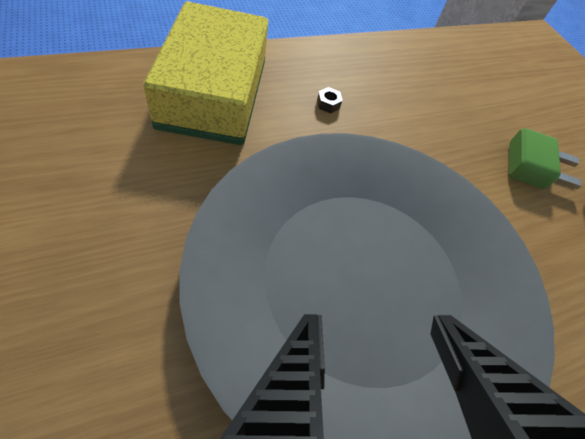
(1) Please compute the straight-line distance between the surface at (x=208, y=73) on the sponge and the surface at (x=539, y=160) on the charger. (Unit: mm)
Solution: 224 millimetres
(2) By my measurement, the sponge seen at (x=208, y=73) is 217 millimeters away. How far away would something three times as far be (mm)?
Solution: 651 millimetres
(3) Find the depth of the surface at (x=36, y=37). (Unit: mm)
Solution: 1155 millimetres
